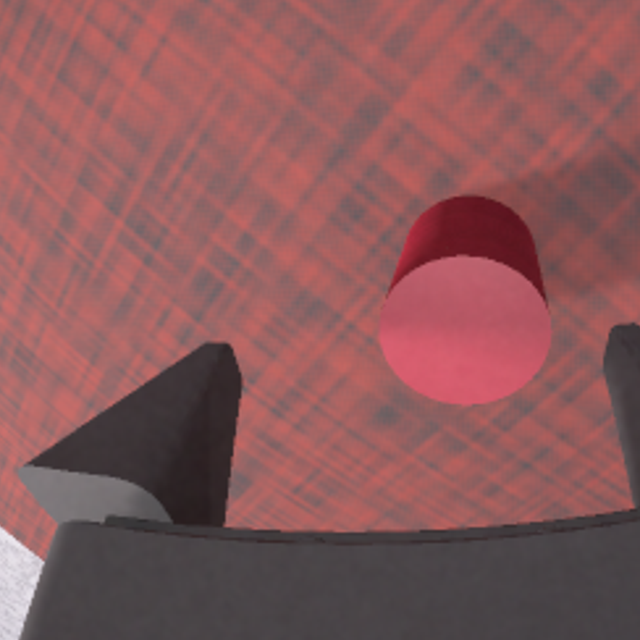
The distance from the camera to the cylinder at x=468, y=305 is 13 cm.
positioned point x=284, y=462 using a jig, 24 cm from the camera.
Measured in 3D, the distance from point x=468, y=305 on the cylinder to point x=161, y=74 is 12 cm.
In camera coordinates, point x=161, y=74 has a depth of 17 cm.
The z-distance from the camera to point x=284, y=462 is 24 cm.
